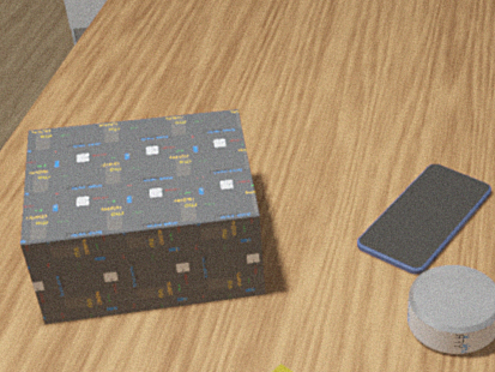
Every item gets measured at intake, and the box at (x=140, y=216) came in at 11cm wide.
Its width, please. 11cm.
